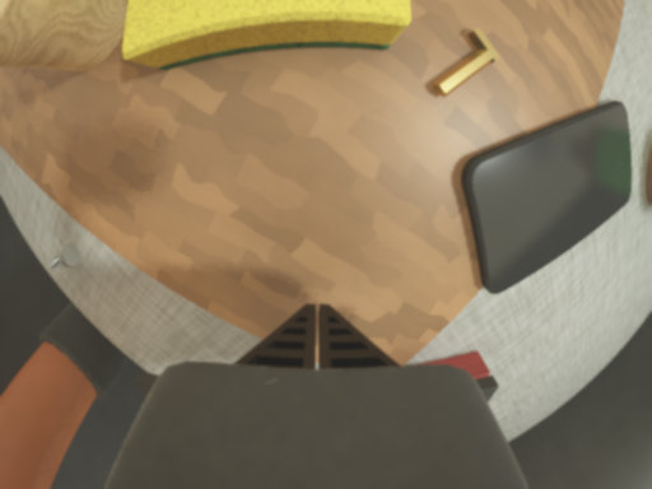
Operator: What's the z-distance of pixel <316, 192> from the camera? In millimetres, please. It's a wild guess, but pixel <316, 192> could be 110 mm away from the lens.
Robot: about 101 mm
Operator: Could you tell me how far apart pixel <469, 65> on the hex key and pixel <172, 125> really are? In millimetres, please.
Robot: about 122 mm
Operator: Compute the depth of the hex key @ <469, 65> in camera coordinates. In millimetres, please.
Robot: about 74 mm
